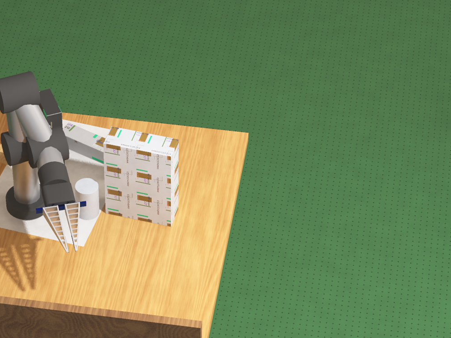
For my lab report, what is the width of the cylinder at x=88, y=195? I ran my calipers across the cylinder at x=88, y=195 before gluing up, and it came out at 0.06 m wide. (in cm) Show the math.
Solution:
Real span = 6.0 cm (from the question)
There's nothing to calculate: the width is 6.0 cm.
